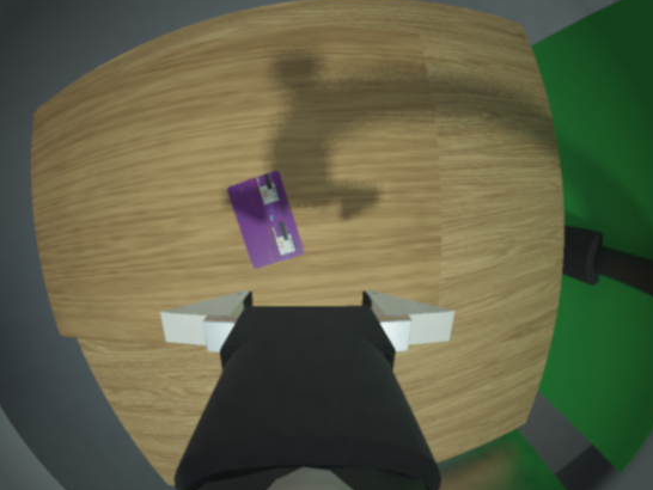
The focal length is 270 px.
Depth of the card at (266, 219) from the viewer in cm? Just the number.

25.8

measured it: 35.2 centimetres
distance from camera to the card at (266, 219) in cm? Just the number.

35.2

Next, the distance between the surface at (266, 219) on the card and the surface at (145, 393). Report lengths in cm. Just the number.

41.5

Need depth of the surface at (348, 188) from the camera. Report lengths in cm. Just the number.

35.6

